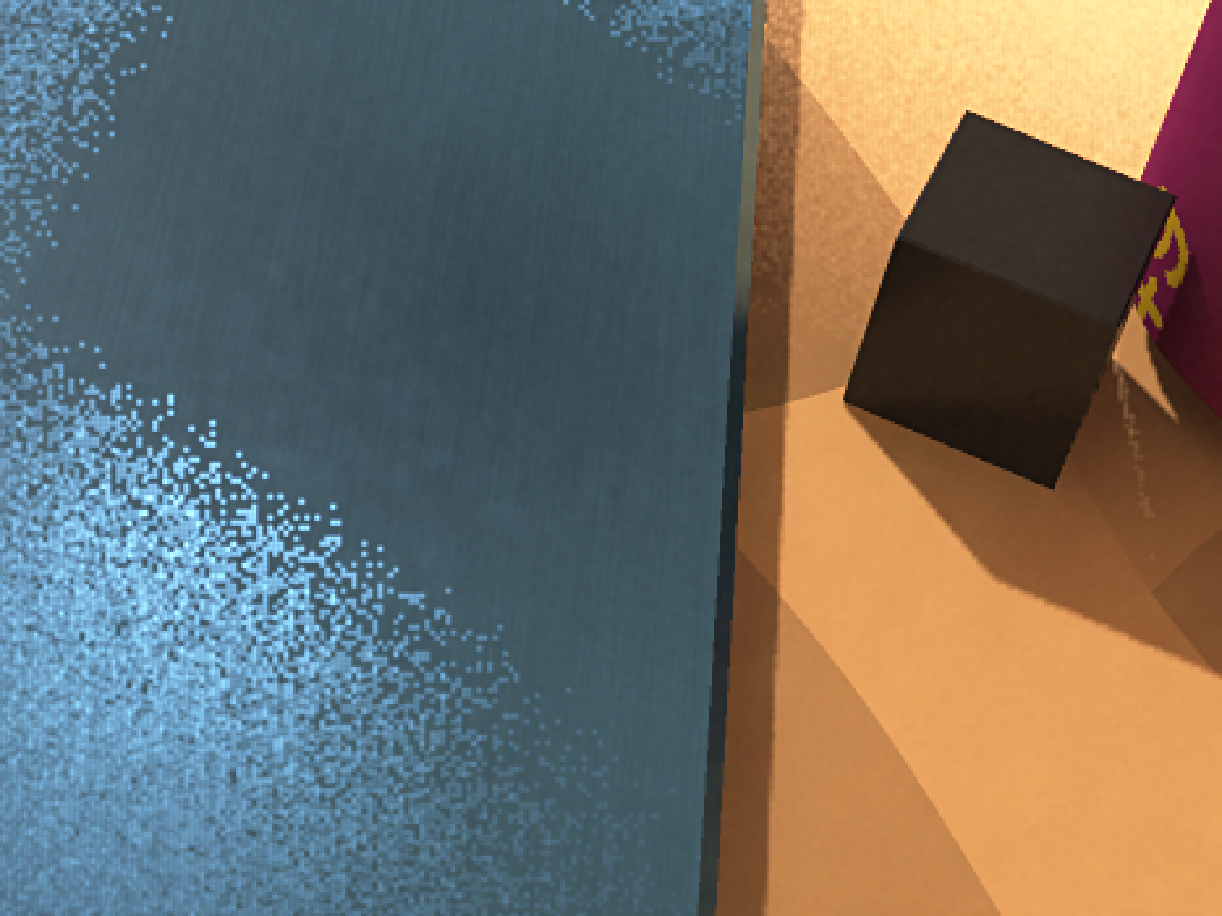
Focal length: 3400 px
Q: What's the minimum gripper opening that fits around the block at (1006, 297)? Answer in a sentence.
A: For the block at (1006, 297), the width is 1 inch.
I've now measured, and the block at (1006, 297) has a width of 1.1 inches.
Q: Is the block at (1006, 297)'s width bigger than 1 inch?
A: Yes.
